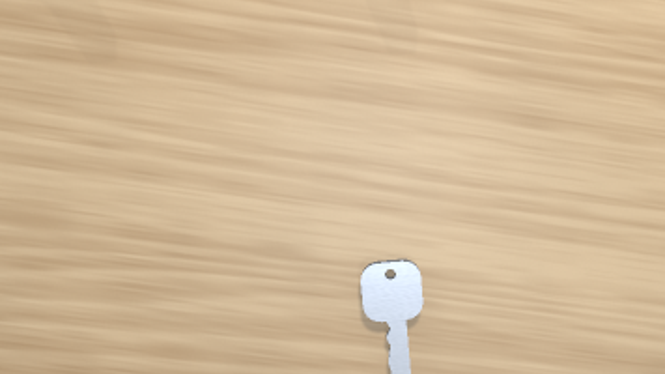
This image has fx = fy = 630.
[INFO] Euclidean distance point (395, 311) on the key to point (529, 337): 2.1 inches
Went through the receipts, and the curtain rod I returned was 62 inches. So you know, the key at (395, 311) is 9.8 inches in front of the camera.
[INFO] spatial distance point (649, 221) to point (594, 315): 1.7 inches
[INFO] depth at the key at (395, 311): 9.8 inches
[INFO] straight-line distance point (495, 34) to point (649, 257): 4.3 inches
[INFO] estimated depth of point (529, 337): 9.8 inches
